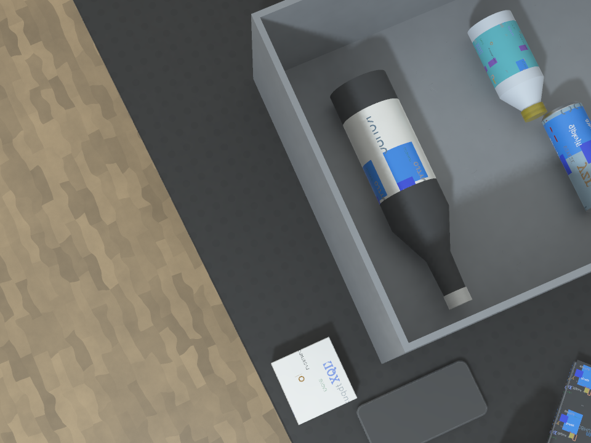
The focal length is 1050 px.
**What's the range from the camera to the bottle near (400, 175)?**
Around 1.26 metres.

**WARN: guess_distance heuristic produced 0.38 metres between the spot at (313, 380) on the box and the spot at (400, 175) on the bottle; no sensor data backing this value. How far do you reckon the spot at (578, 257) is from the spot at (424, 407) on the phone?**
Somewhere around 0.27 metres.

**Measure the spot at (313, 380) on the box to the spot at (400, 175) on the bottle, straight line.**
Around 0.27 metres.

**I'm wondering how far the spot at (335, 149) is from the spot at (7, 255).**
~0.93 metres

